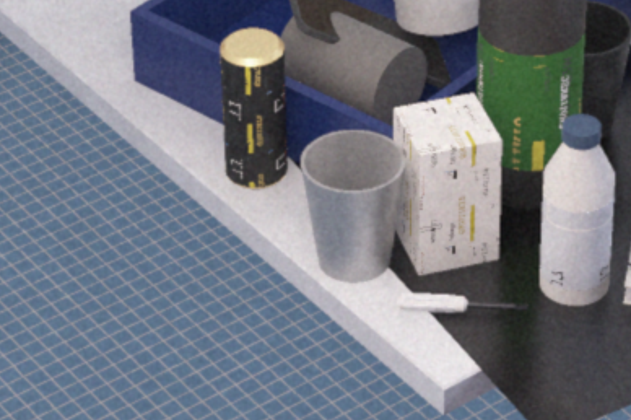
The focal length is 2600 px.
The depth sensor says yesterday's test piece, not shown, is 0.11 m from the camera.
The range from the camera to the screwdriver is 2.07 m.
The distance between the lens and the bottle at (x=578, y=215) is 2.03 m.
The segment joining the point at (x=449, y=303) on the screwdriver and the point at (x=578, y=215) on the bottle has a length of 0.13 m.
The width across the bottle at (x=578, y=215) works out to 0.05 m.
